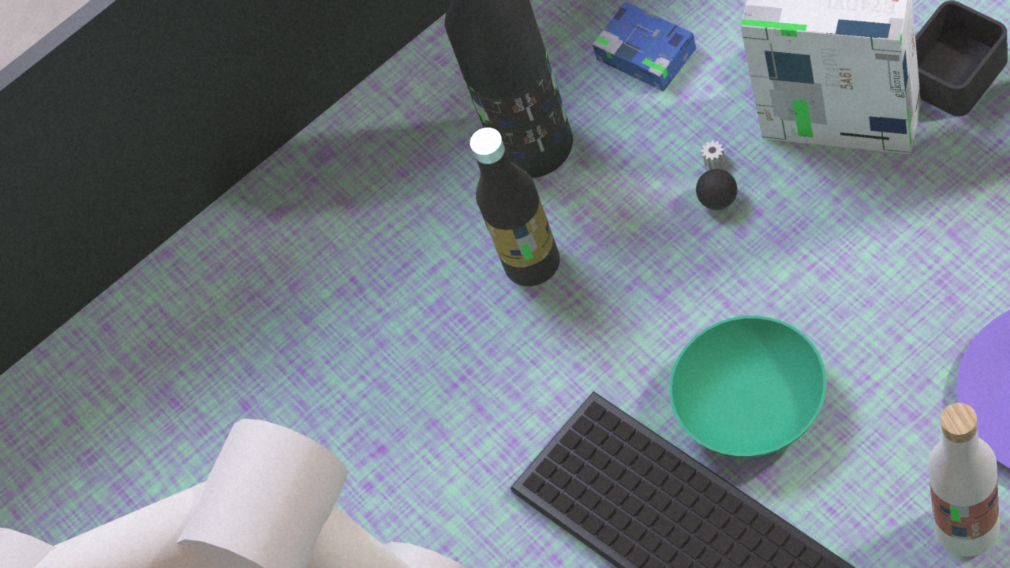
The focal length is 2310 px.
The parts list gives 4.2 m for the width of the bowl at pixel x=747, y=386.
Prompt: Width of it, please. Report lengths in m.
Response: I think there's been a mix-up: it looks like 0.15 m, not 4.2 m.

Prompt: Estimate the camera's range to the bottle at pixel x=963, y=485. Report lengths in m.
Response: ~2.02 m

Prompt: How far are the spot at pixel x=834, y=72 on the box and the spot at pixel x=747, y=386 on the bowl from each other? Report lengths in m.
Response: ~0.32 m

